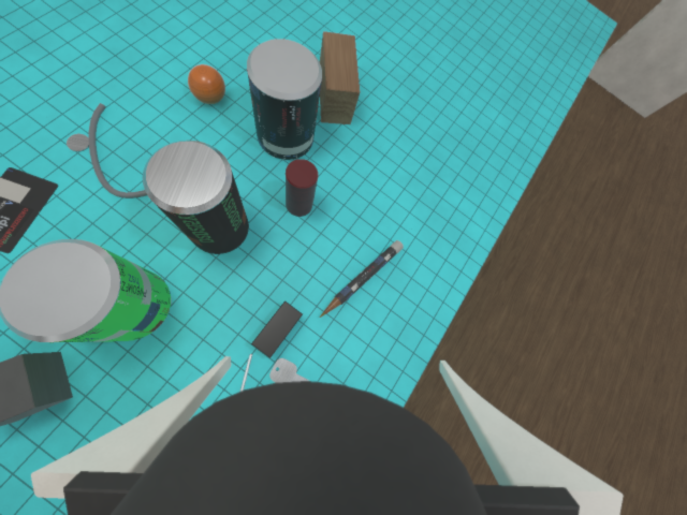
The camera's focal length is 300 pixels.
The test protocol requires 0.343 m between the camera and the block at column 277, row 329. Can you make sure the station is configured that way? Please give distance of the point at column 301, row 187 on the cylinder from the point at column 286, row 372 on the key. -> 0.196 m
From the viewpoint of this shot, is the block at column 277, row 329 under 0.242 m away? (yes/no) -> No
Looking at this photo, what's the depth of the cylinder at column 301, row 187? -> 0.299 m
